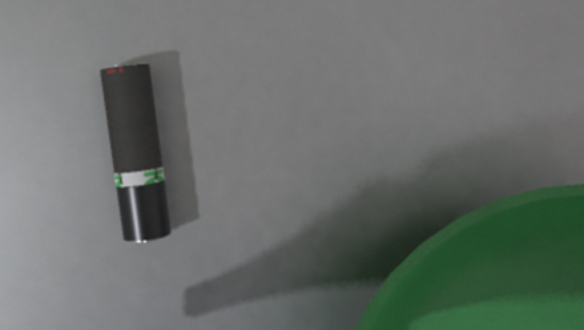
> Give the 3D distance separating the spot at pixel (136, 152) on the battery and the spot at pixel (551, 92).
12.8 cm.
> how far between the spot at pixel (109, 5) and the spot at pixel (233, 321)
10.3 cm.
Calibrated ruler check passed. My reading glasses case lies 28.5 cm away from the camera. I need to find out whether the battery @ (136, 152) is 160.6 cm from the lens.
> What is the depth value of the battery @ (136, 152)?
18.6 cm.
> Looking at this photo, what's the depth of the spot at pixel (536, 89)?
22.1 cm.
